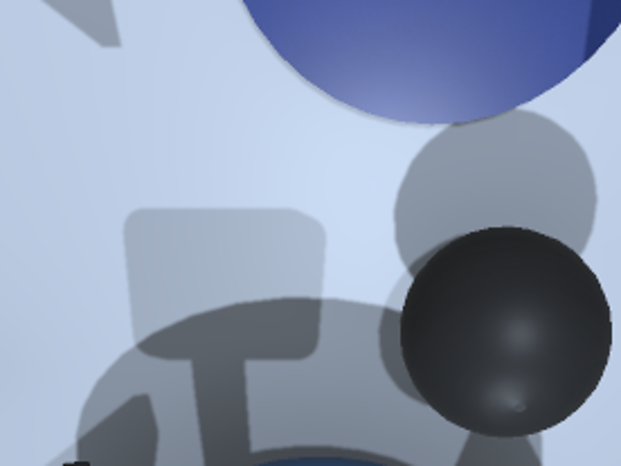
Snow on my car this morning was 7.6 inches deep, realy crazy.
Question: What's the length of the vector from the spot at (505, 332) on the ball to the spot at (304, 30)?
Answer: 3.3 inches

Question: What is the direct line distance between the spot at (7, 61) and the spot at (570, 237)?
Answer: 6.1 inches

